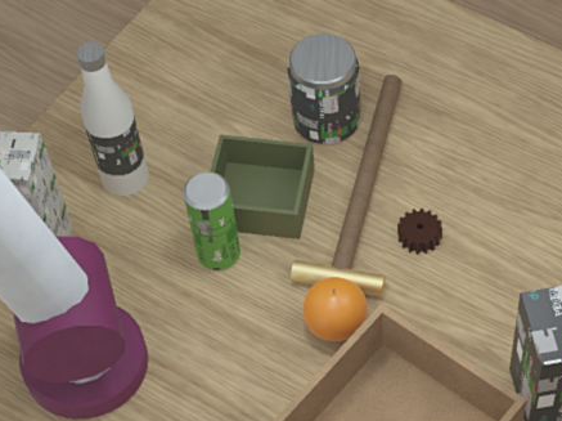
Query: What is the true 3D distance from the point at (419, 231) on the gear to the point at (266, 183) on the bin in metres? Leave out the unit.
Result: 0.21
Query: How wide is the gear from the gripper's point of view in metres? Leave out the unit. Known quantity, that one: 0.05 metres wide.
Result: 0.05
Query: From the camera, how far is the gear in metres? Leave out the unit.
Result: 1.56
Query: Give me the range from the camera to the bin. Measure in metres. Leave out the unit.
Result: 1.61
